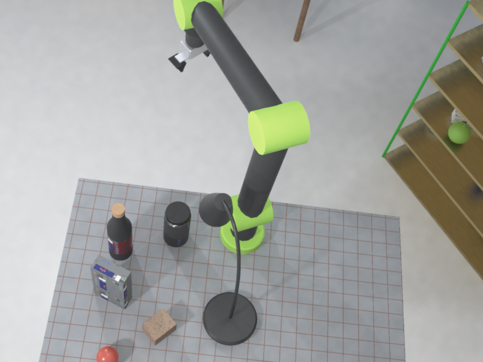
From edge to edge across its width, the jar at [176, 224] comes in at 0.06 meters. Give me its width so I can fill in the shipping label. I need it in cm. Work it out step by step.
Real size ≈ 6.0 cm (your figure)
There's nothing to calculate: the width is 6.0 cm.
